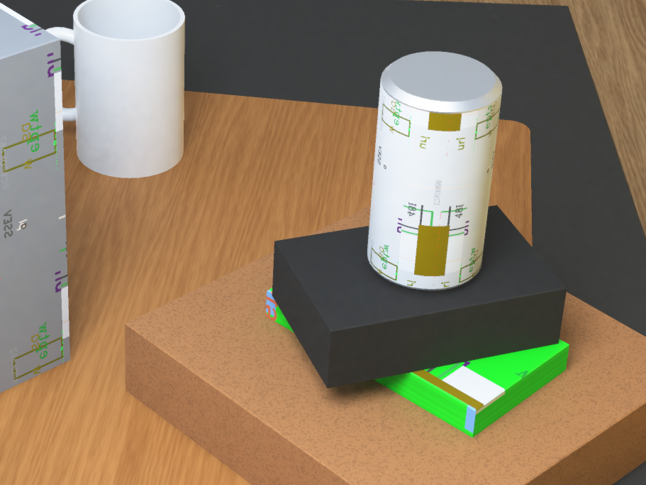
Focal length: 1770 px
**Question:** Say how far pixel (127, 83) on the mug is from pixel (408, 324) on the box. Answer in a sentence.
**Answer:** The distance is about 0.368 m.

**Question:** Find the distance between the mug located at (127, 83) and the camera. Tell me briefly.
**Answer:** Depth: 1.253 m.

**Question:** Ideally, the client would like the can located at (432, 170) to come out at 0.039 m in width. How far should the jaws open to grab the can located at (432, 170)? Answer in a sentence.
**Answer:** It measures about 0.065 m.

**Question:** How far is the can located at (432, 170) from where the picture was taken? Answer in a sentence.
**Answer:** That's 0.95 m.

